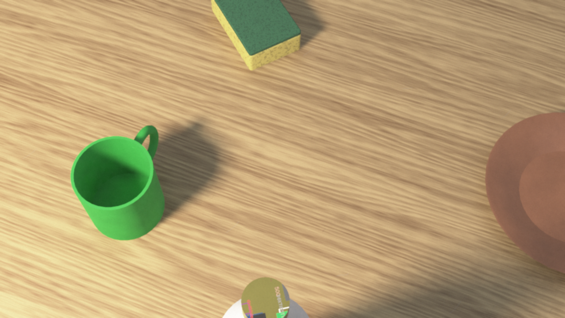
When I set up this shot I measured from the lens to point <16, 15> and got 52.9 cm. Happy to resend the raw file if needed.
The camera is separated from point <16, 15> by 52.9 cm.
